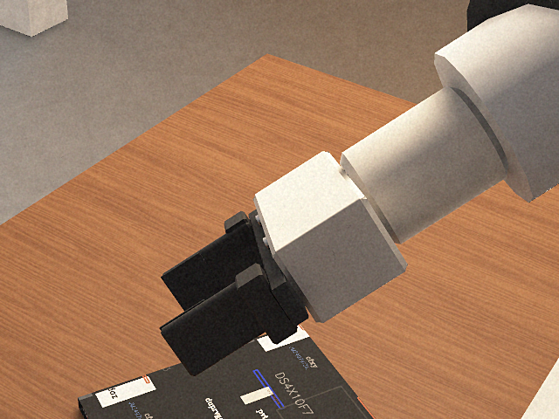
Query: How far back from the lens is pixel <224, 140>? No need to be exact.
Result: Roughly 1.16 m from the viewpoint.
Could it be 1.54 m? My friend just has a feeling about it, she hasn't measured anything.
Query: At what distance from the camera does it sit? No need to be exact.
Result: The camera is 1.16 m from pixel <224, 140>.
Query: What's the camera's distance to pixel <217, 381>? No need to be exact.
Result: Estimated at 0.84 m.
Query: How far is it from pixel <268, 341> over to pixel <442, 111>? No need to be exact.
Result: Around 0.52 m.
